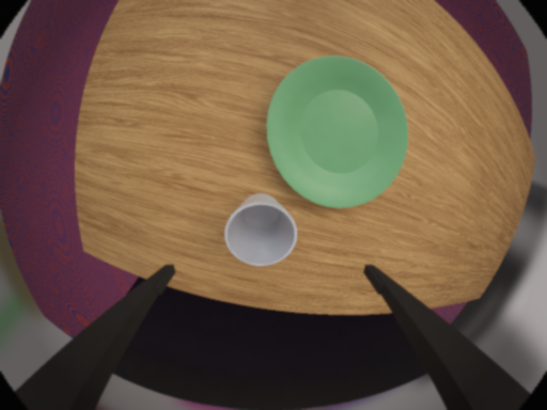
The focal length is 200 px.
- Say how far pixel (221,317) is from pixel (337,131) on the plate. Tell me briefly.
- About 68.9 centimeters, straight-line.
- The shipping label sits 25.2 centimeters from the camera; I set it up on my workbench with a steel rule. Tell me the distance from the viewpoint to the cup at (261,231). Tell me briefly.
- 29.6 centimeters or so.
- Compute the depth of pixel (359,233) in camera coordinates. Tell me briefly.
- Somewhere near 32.2 centimeters.
